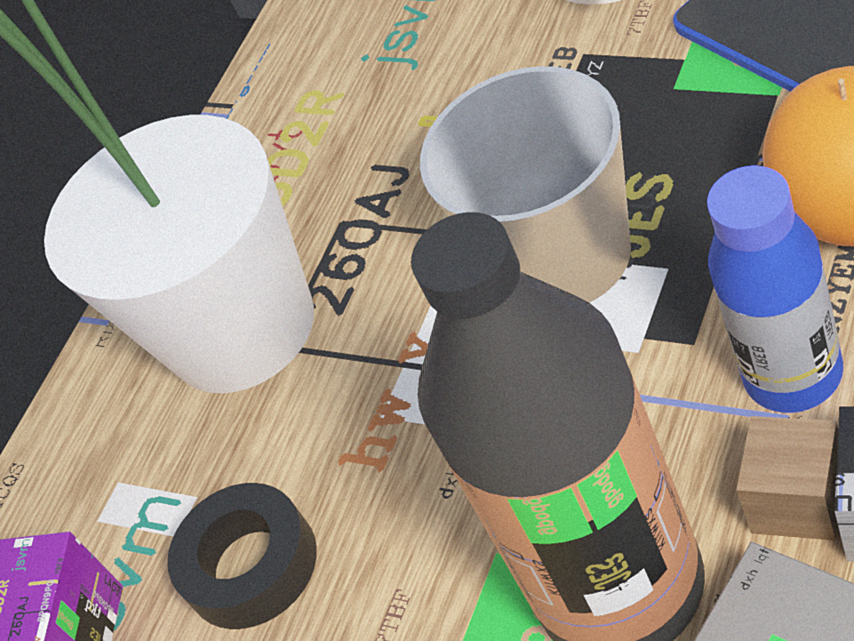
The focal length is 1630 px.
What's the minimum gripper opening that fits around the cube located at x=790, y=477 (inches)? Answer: Approximately 1.4 inches.
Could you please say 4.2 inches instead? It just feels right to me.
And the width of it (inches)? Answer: Approximately 1.4 inches.
